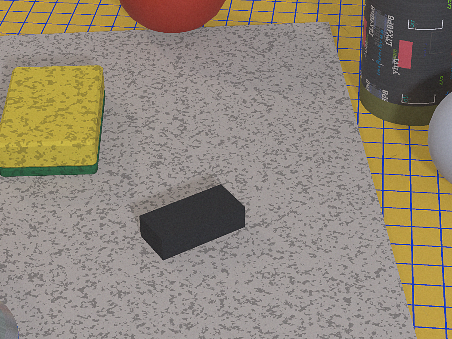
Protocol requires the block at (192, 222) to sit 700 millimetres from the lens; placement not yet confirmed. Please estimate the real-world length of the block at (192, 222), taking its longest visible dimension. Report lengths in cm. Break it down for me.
Depth ≈ 66.7 cm
Edge pixels: (145, 240), (240, 202)
Size in the image = √((240 - 145)² + (240 - 202)²) = 102 px
Focal length ≈ 1180 px
Actual size = depth · size in the image / focal length = 66.7 · 102 / 1180 = 5.8 cm
